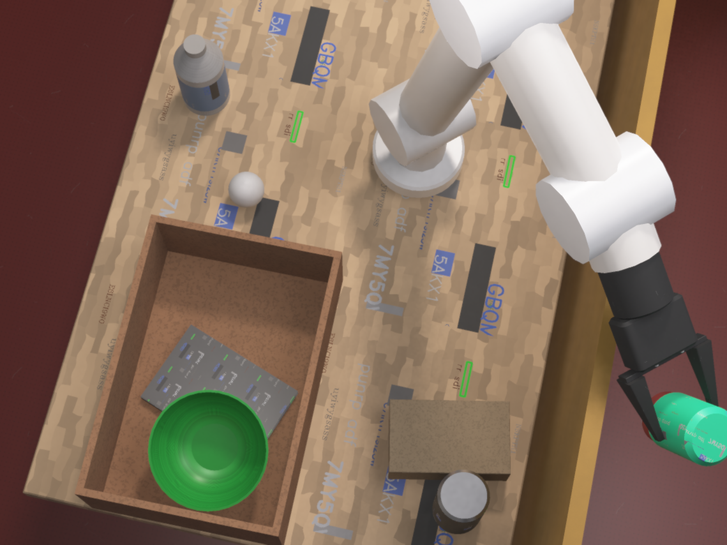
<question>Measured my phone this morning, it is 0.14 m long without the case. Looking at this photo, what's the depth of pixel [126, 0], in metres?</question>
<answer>2.75 m</answer>
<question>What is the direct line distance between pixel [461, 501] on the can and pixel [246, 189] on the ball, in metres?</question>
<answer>0.53 m</answer>
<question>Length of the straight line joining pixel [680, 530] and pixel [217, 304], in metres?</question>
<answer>1.03 m</answer>
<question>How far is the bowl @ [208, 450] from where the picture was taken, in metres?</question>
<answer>1.8 m</answer>
